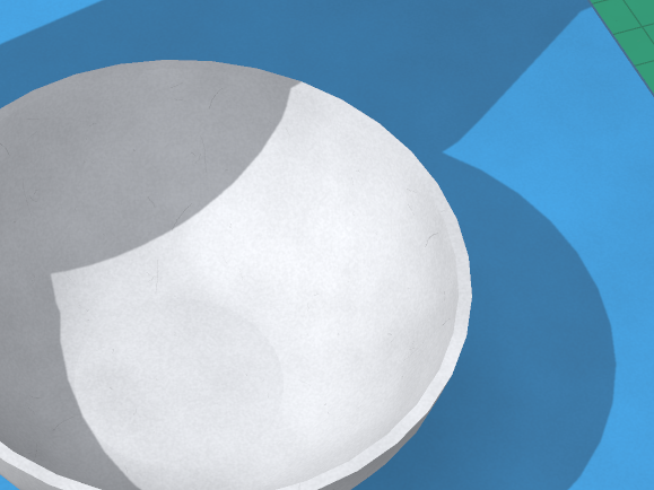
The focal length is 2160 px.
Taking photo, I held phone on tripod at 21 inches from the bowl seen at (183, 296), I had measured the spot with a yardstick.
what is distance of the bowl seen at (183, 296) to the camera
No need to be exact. 21 inches.
